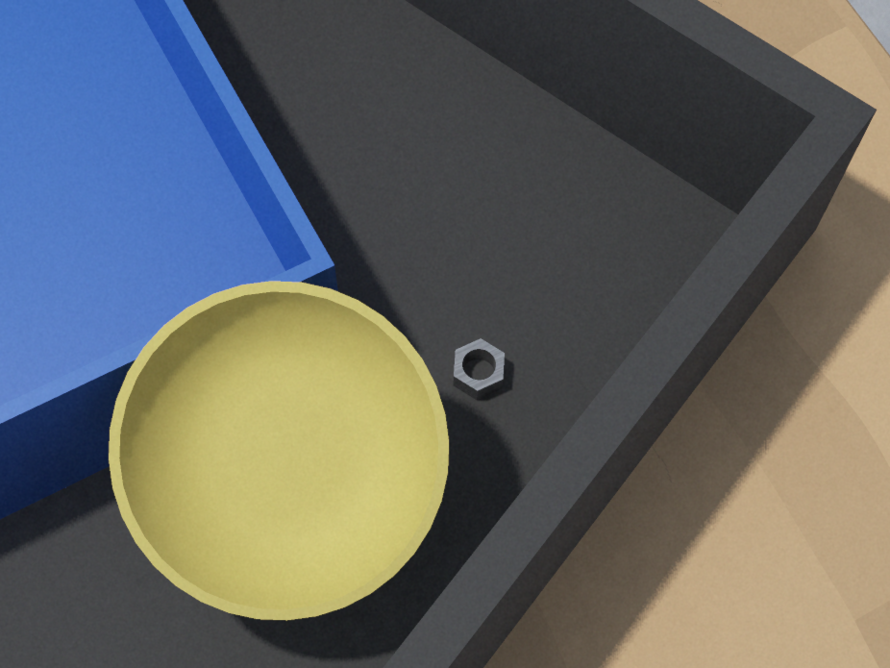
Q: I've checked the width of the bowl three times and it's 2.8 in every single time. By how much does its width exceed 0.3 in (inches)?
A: 2.5 in
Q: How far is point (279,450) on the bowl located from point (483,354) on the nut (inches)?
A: 2.5 in
